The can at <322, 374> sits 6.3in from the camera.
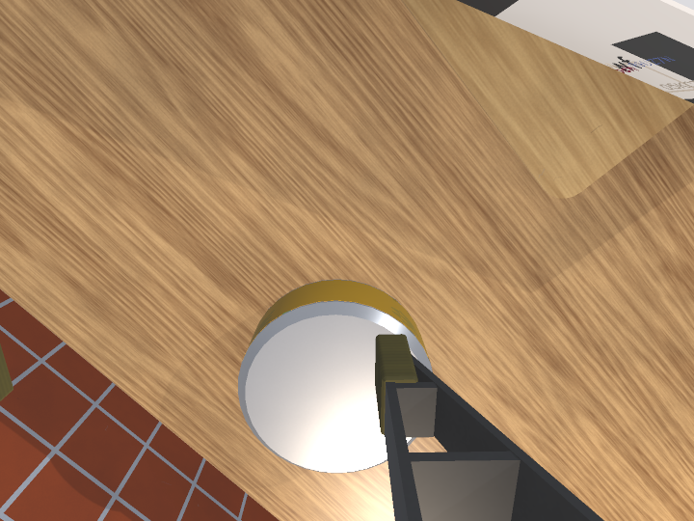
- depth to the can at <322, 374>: 6.3in
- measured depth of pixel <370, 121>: 6.4in
